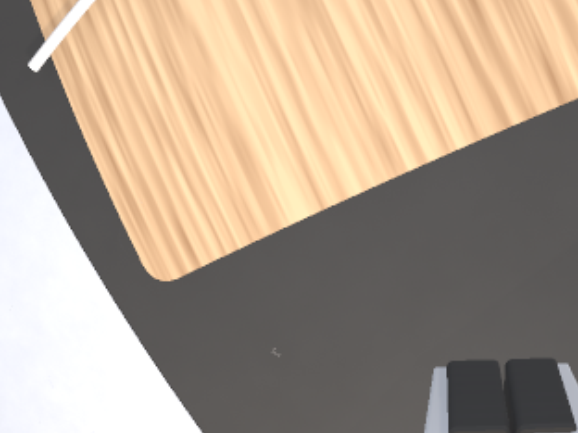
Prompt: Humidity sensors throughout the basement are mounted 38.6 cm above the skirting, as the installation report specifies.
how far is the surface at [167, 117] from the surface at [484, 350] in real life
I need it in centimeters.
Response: 18.3

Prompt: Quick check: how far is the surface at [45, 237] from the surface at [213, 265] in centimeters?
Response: 105.3

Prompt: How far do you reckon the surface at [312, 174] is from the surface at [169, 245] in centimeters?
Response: 7.5

